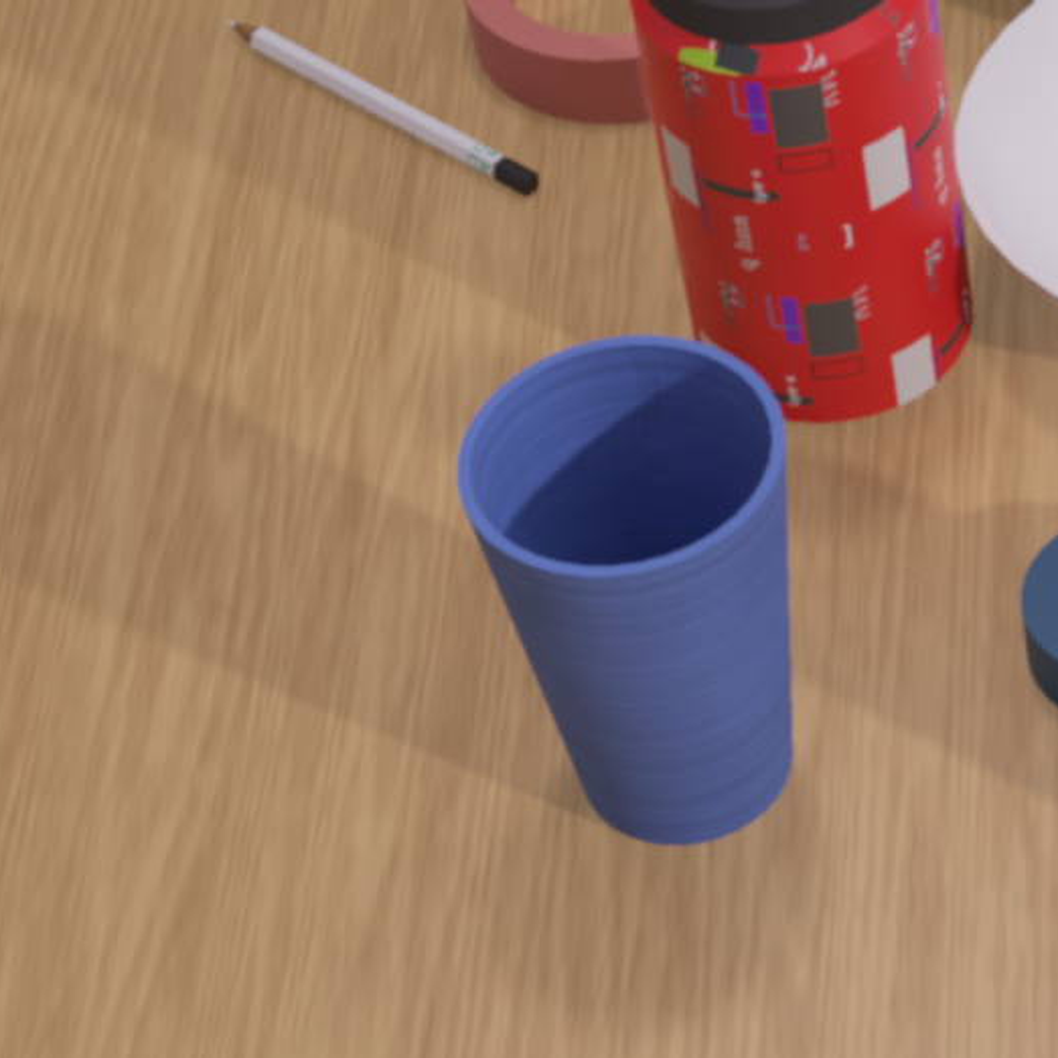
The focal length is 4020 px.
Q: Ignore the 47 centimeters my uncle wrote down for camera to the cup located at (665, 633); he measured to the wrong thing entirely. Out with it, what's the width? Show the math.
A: Depth ≈ 90.6 cm
Endpoints: (500, 594), (786, 586)
Apparent size = √((786 - 500)² + (594 - 586)²) = 286 px
Physical size = depth · apparent size / focal length = 90.6 · 286 / 4020 = 6.4 cm
